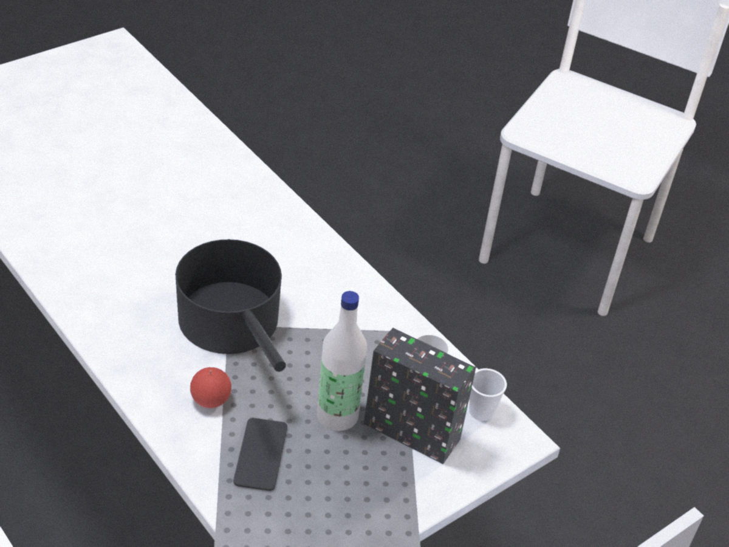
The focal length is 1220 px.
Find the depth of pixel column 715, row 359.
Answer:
about 338 centimetres
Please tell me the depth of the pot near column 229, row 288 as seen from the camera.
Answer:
about 242 centimetres
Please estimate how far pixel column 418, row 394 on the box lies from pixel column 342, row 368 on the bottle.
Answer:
about 14 centimetres
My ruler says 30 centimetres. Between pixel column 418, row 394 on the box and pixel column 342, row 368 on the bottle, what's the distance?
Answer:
30 centimetres
